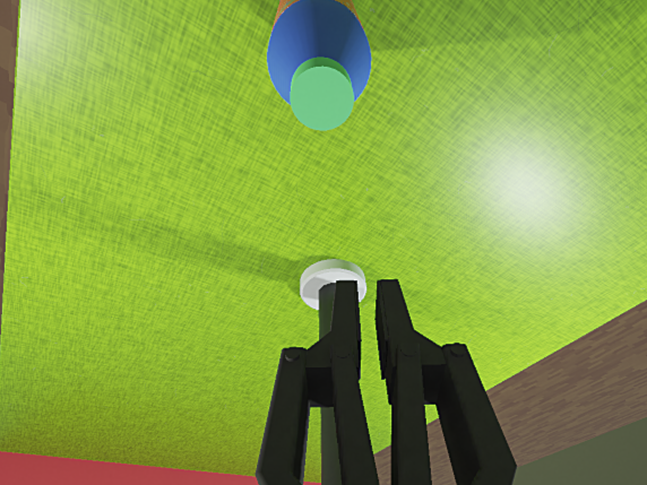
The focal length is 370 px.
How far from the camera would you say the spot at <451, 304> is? 56 centimetres
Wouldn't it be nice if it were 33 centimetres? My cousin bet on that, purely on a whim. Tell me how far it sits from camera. 56 centimetres
